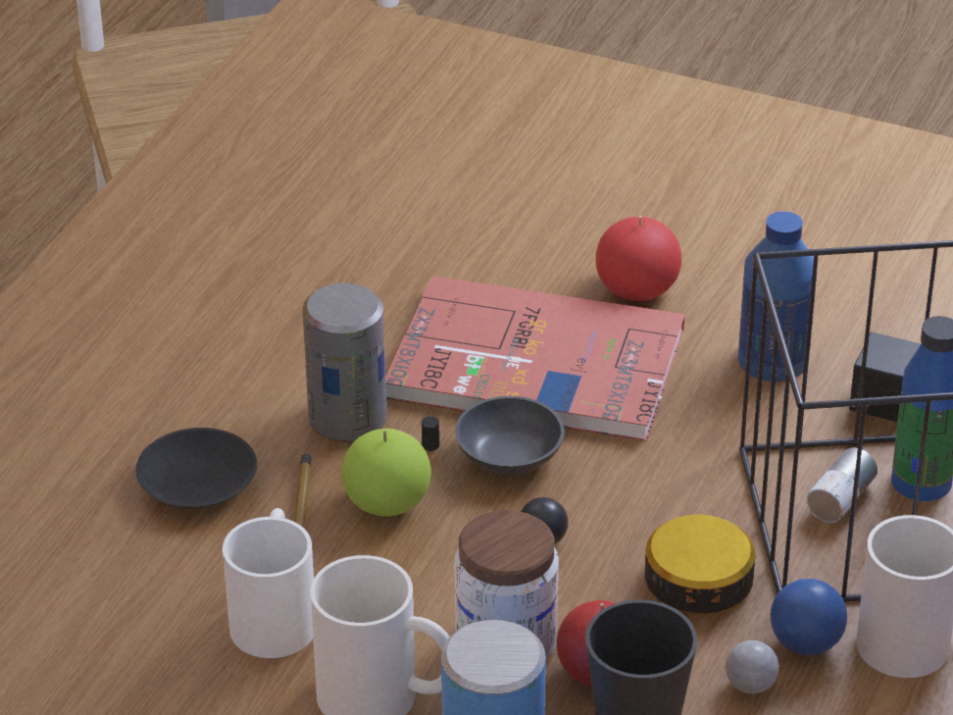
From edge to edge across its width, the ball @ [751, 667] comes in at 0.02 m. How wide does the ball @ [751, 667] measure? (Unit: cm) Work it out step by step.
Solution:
Actual span ≈ 2.0 cm (from the question)
So the width is 2.0 cm.
